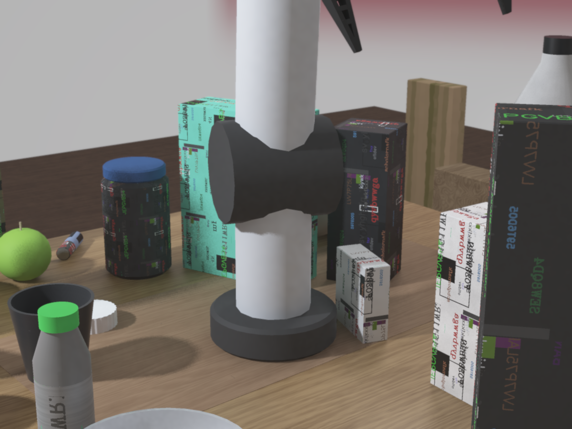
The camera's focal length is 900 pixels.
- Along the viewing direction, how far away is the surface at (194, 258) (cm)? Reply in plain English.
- It's 113.4 cm away.
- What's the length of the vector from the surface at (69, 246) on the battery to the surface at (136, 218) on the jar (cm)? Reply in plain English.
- 14.8 cm
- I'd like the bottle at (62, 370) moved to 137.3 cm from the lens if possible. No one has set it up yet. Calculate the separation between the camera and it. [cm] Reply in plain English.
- The depth is 67.9 cm.
